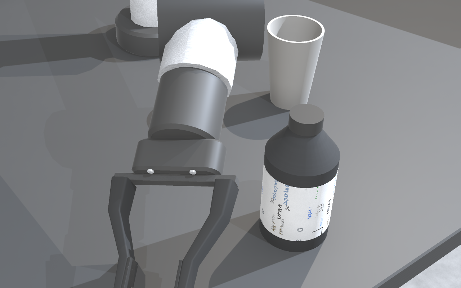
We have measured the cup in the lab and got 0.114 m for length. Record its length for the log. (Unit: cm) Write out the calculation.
Real size = 11.4 cm (from the question)
No estimate is needed, so the answer is 11.4 cm.
